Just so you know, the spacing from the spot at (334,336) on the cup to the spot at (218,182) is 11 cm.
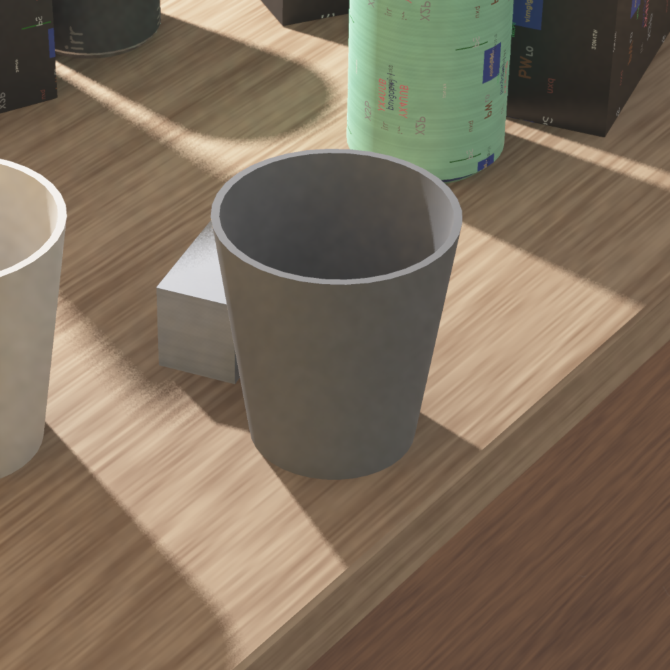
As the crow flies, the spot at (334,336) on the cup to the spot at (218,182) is 11 cm.
